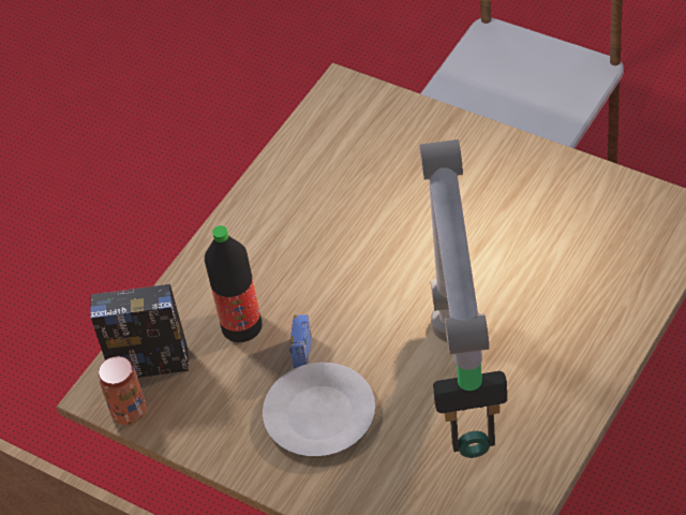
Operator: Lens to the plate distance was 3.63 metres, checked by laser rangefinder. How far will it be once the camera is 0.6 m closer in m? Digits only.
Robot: 3.03
